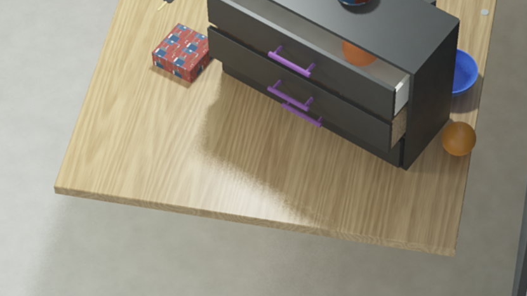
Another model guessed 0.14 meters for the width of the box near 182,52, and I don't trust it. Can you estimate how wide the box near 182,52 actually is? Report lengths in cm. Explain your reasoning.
Distance from the camera ~ 390.4 cm
Edges: (161, 41), (207, 64)
Span in the image = sqrt((207 - 161)**2 + (64 - 41)**2) = 51 px
Focal length ~ 1680 px
True span = distance from the camera * span in the image / focal length = 390.4 * 51 / 1680 = 11.9 cm
